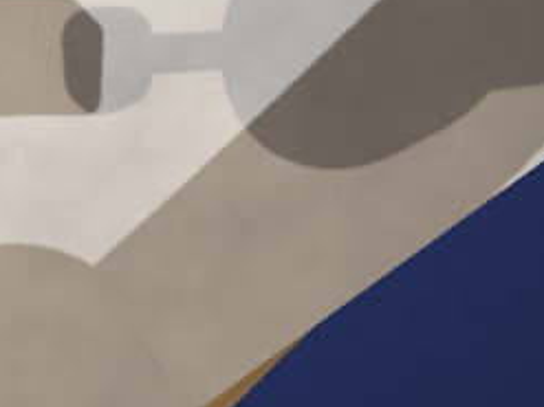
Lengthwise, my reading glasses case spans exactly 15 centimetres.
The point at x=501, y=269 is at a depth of 147.7 centimetres.
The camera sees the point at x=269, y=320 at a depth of 30.2 centimetres.
